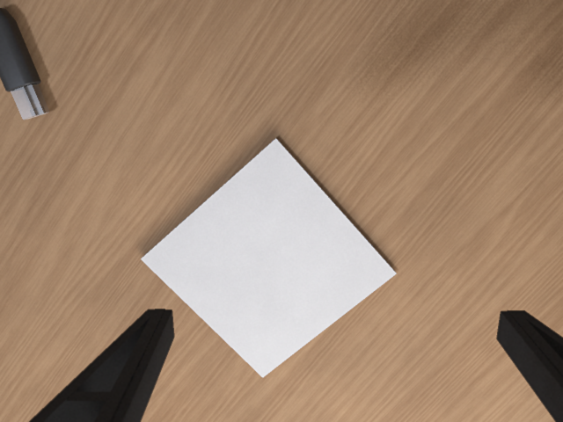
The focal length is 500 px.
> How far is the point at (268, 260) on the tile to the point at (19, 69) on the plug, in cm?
15.8 cm
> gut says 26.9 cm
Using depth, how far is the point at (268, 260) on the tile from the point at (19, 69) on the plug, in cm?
15.8 cm
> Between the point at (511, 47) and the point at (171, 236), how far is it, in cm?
20.2 cm
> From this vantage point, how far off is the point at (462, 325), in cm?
29.5 cm
